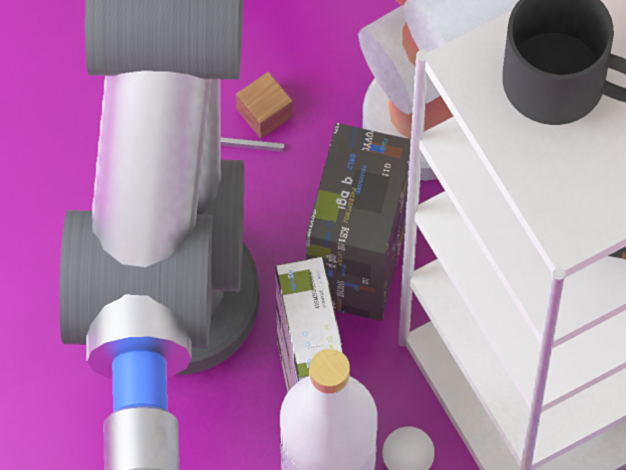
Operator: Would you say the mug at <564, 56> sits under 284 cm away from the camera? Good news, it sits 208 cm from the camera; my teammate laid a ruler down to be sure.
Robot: Yes
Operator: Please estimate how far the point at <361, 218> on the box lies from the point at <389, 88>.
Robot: 10 cm
